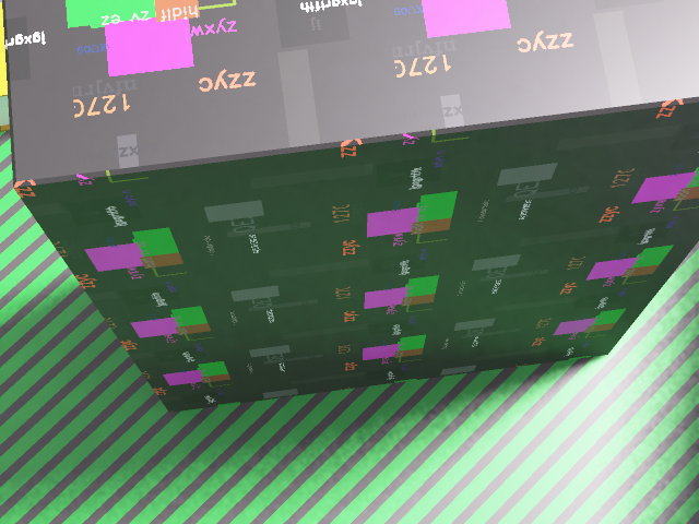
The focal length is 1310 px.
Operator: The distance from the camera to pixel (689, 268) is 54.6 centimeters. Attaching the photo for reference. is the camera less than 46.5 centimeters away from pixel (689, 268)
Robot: No
